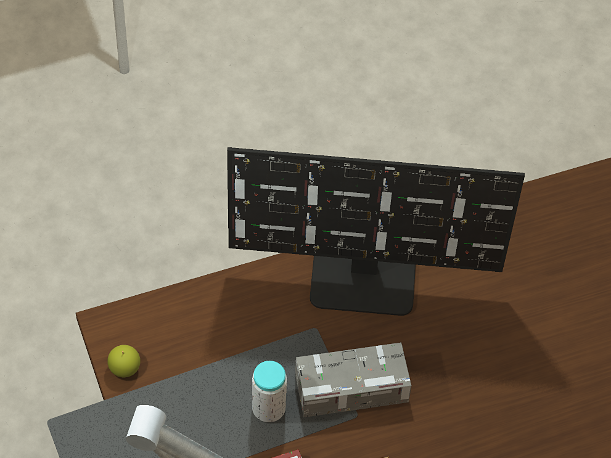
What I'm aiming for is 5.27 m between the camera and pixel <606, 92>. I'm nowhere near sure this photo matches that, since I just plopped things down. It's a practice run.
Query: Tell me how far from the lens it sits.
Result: 4.89 m.
